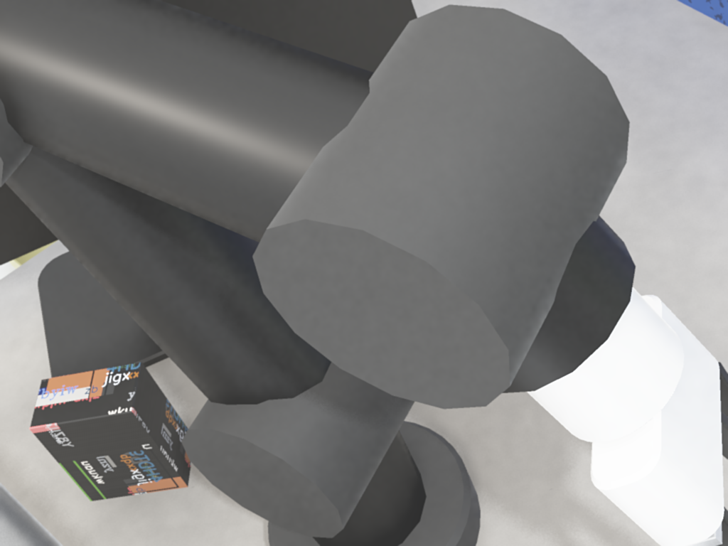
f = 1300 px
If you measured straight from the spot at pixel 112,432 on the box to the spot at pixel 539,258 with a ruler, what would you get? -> It's about 0.52 m.
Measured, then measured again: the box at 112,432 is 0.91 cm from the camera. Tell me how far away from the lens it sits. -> 0.91 cm can't be right. It looks like about 0.91 m.
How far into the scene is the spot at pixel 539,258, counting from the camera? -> Close to 0.47 m.
